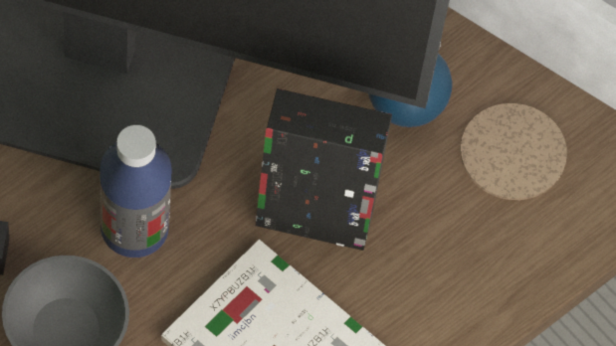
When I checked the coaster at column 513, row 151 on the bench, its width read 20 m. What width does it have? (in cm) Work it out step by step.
20 m can't be right, so I'll go by the picture.
Distance ≈ 241.1 cm
Edges: (461, 151), (566, 151)
Span in the image = 566 − 461 = 105 px
Focal length ≈ 2880 px
Physical span = distance × span in the image / focal length = 241.1 × 105 / 2880 = 8.8 cm
